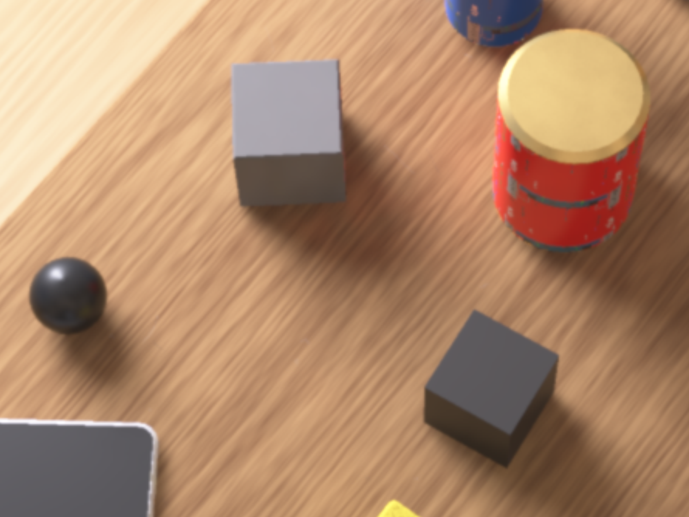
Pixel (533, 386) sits 45.9 in from the camera.
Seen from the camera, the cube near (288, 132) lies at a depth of 48 in.
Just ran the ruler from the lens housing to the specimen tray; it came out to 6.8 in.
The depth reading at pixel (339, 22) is 51.6 in.
